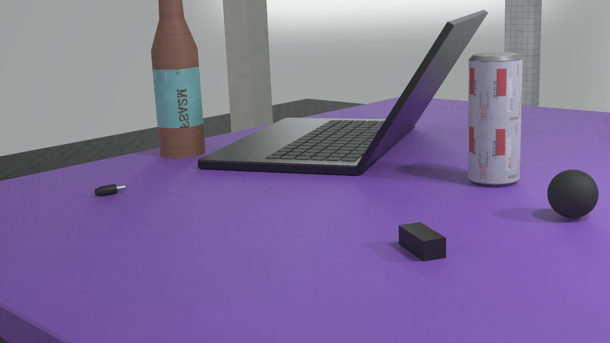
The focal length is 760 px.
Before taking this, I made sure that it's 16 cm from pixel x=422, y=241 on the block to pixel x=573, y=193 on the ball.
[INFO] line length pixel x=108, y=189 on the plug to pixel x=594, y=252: 49.2 cm
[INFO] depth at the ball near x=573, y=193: 65.3 cm
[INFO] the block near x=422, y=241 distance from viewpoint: 58.3 cm
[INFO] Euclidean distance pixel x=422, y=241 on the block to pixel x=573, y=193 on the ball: 16 cm
